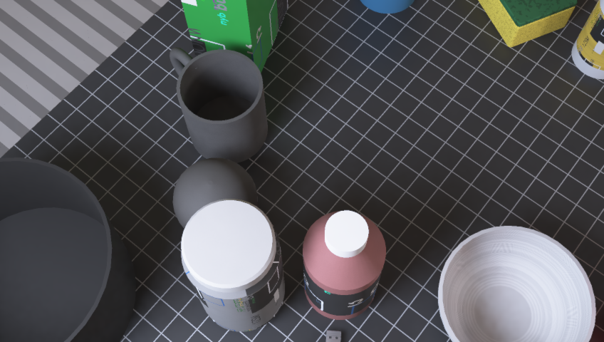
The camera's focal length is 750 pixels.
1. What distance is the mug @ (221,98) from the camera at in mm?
About 705 mm
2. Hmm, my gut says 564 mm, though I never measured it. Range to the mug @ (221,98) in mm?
About 705 mm
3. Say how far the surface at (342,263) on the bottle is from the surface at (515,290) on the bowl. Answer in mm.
About 184 mm
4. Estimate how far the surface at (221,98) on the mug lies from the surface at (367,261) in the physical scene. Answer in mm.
About 251 mm
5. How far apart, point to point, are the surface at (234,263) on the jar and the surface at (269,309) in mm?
About 92 mm
